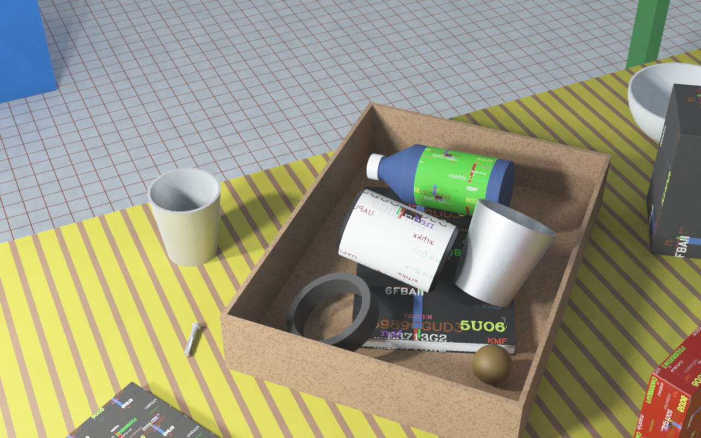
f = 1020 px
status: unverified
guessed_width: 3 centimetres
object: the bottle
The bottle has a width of 7 centimetres.
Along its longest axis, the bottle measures 17 centimetres.
